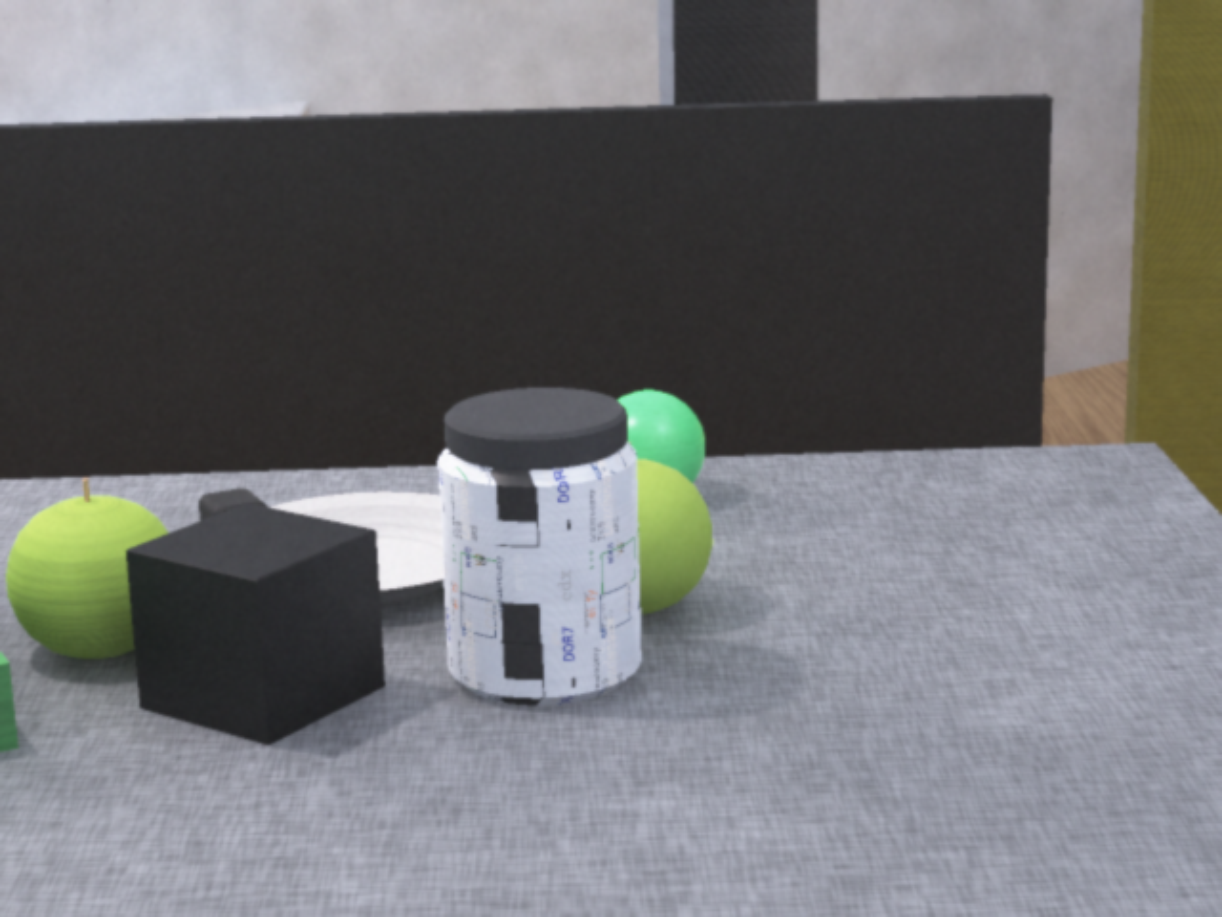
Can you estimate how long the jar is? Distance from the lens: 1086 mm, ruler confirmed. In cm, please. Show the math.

Depth ≈ 108.6 cm (as stated)
Edge pixels: (536, 388), (543, 703)
Apparent span = √((543 - 536)² + (703 - 388)²) = 315 px
Focal length ≈ 2290 px
Real span = depth · apparent span / focal length = 108.6 · 315 / 2290 = 14.9 cm
